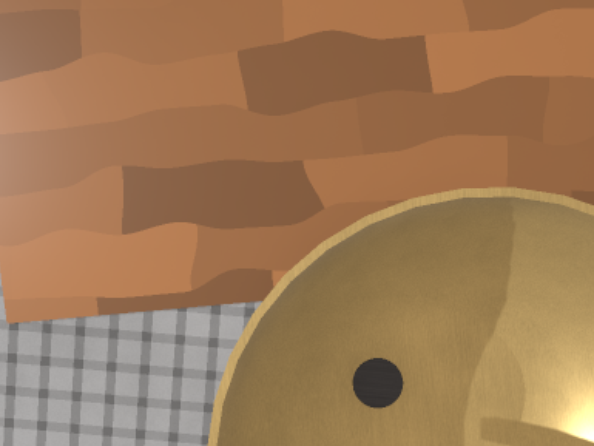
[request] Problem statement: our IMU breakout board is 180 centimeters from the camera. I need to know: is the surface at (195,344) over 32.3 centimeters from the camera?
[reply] no
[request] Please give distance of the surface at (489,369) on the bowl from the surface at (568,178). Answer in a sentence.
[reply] From the surface at (489,369) on the bowl to the surface at (568,178) it is 9.4 centimeters.
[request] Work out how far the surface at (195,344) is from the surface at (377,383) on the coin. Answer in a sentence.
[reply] Going straight from the surface at (377,383) on the coin to the surface at (195,344) covers 8.6 centimeters.
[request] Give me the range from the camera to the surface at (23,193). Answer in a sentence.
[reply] Measured from the camera, the surface at (23,193) is 25.1 centimeters away.
